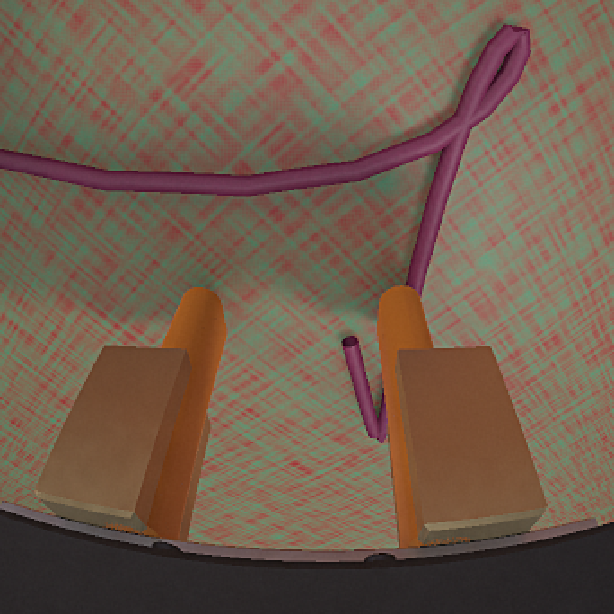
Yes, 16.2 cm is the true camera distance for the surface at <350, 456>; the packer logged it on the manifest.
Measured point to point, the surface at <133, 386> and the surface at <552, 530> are 7.9 cm apart.
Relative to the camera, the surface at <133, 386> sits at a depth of 7.8 cm.
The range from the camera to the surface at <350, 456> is 16.2 cm.
